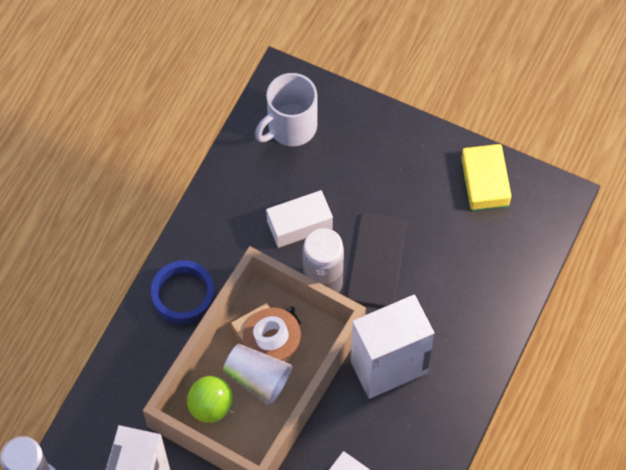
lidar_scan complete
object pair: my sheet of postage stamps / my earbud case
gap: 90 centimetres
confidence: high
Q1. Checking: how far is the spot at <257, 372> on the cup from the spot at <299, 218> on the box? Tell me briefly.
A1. approx 27 centimetres

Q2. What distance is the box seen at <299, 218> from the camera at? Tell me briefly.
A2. The depth is 269 centimetres.

